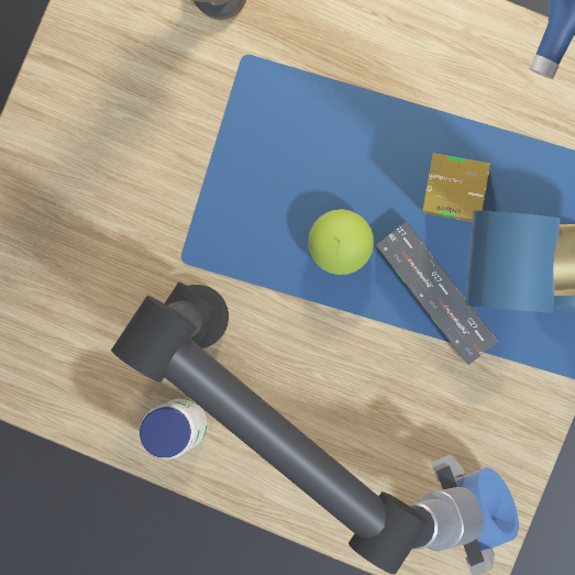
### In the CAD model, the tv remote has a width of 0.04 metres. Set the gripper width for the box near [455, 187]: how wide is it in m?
About 0.07 metres.

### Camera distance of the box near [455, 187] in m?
About 2.54 metres.

